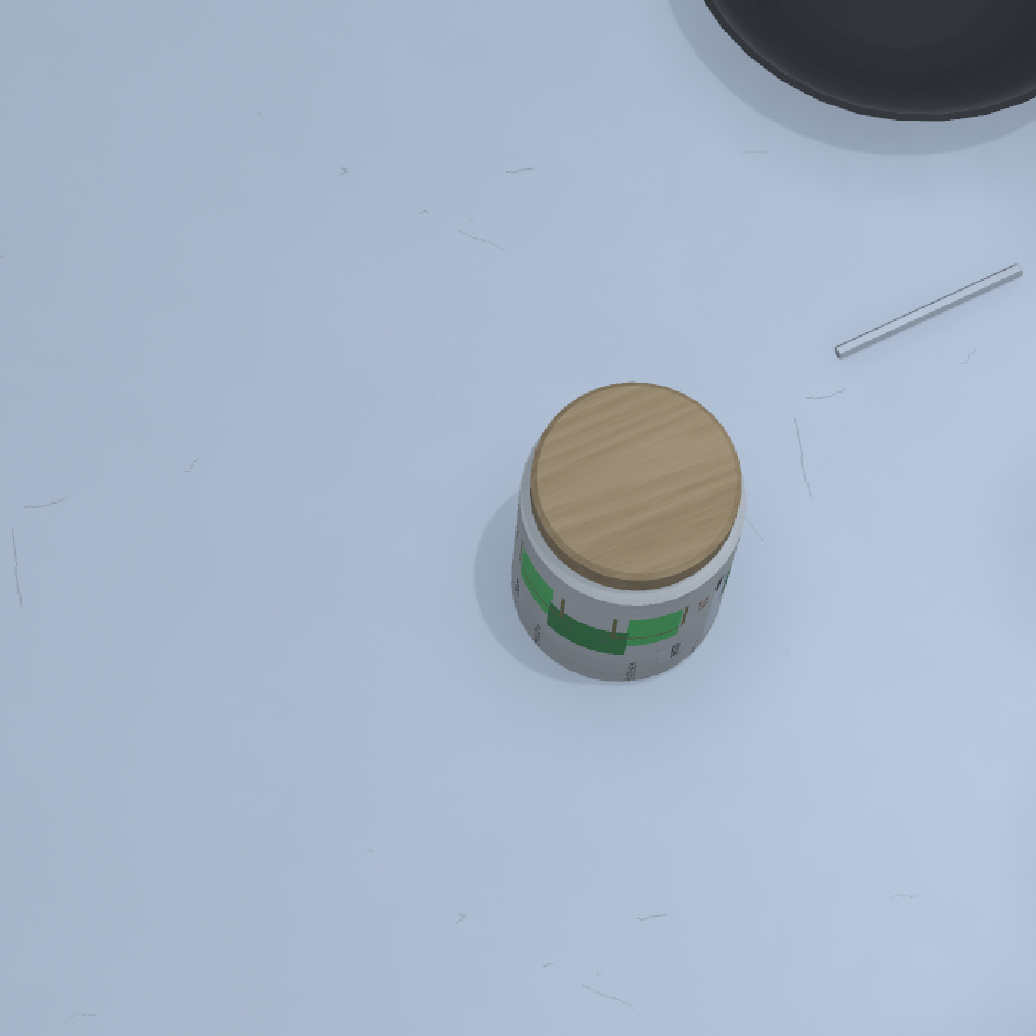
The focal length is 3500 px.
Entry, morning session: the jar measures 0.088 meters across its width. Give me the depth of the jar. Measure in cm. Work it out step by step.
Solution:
True span ≈ 8.8 cm (given)
Edge pixels: (518, 510), (734, 553)
Apparent span = √((734 - 518)² + (553 - 510)²) = 220 px
Distance = focal length × true span / apparent span = 3500 × 8.8 / 220 = 140.0 cm
